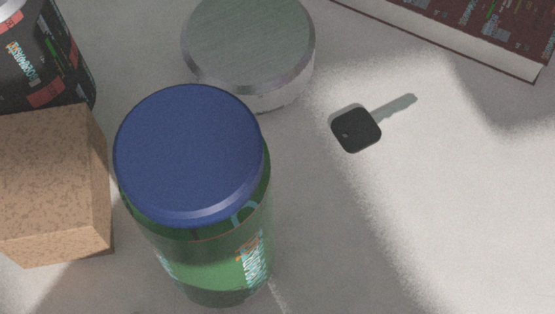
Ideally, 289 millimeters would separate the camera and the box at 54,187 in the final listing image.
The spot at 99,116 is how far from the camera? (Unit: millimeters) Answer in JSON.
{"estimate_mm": 418}
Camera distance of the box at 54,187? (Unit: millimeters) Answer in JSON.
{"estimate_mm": 345}
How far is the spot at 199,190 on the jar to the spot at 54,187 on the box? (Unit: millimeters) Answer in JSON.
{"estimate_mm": 141}
